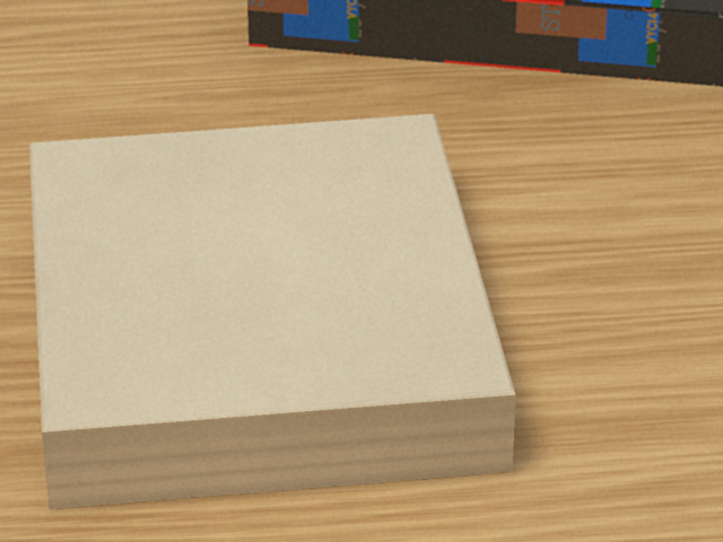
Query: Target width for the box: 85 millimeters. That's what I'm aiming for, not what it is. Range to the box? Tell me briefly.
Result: Somewhere near 549 millimeters.
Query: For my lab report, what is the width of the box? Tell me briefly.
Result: About 95 millimeters.
